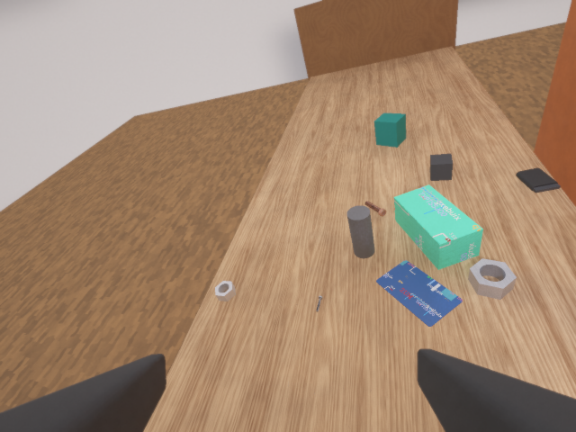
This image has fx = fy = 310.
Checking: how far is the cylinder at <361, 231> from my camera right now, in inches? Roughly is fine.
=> 16
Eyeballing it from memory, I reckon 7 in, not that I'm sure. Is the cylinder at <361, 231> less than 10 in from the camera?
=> No
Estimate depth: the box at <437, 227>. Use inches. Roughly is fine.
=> 15
